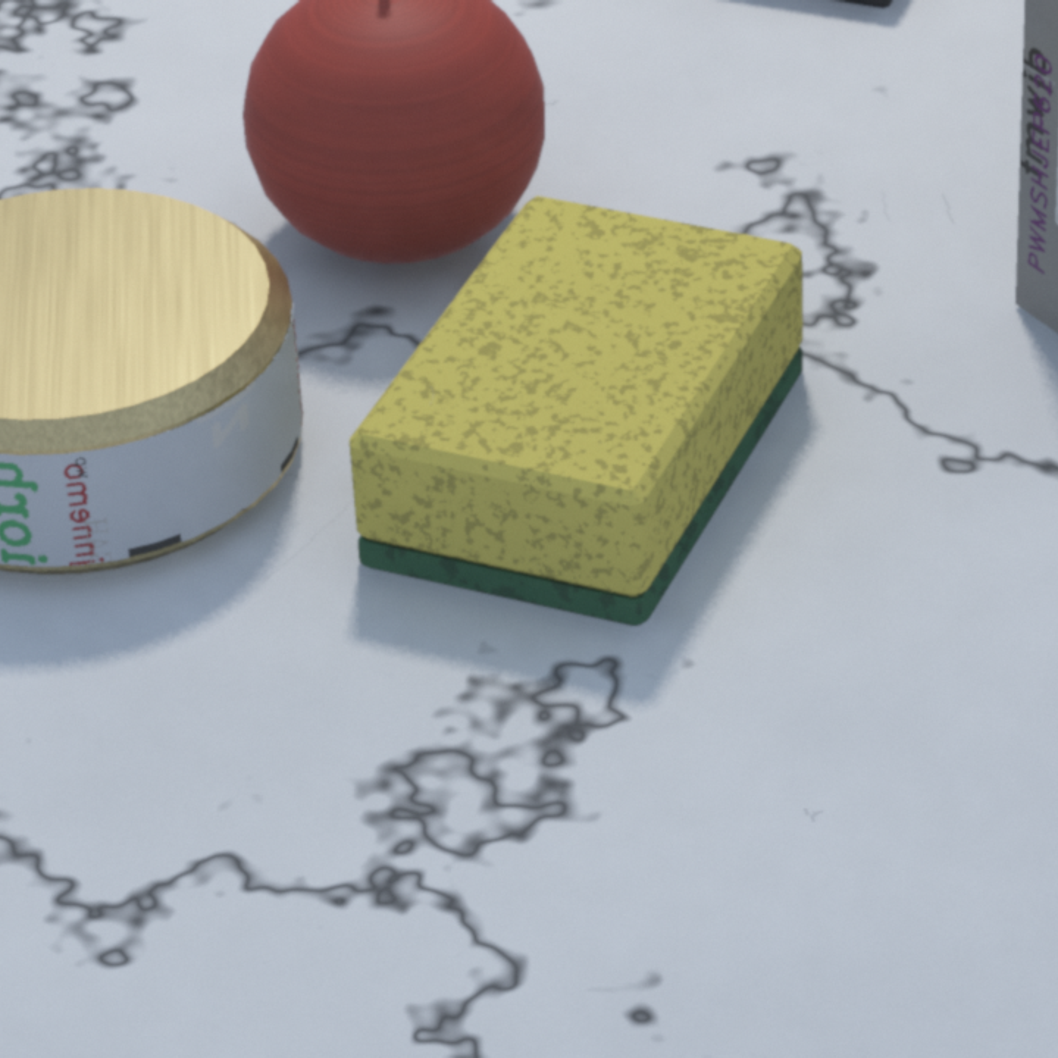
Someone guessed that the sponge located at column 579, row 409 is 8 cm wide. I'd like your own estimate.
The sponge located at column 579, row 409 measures 6 cm across.
